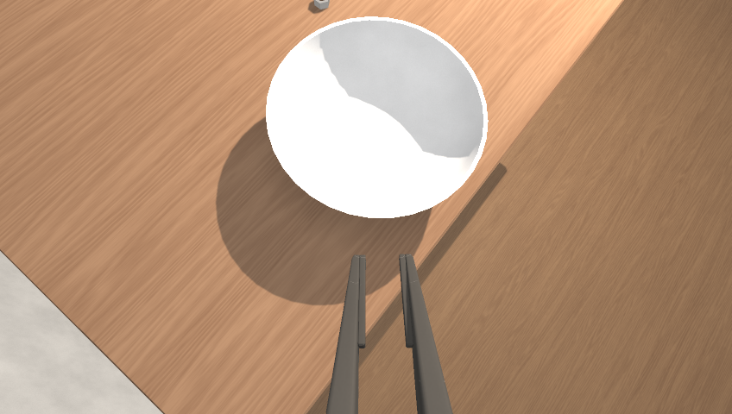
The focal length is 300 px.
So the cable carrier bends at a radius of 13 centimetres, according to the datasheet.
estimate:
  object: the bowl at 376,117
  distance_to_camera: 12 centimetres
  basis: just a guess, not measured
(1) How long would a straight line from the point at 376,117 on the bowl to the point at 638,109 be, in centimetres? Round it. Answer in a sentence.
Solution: It's about 120 centimetres.
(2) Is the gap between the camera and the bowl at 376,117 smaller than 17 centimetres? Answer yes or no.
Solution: no
